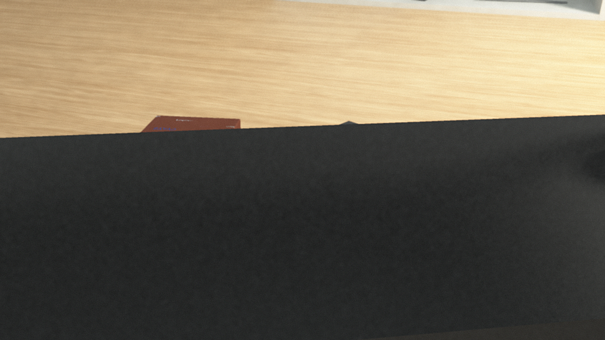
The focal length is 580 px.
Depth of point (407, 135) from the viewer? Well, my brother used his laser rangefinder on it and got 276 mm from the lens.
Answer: 276 mm
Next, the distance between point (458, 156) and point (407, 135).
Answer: 31 mm
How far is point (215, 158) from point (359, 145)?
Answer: 65 mm
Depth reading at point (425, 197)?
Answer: 218 mm
